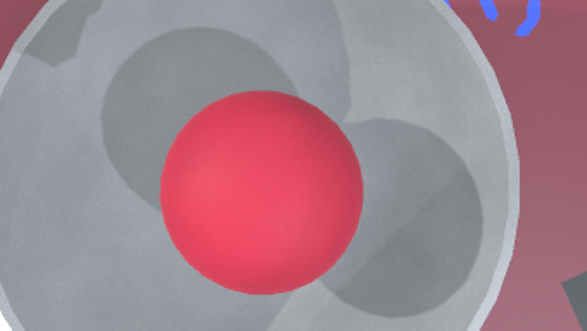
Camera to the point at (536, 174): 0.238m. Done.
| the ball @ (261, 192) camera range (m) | 0.185 |
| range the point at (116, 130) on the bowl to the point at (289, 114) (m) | 0.051 |
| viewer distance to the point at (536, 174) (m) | 0.238 |
